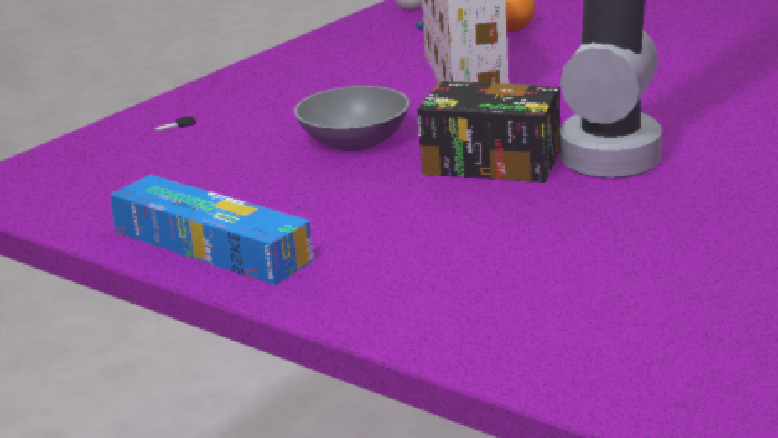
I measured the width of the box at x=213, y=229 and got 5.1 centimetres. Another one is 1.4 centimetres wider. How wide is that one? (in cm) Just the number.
6.5
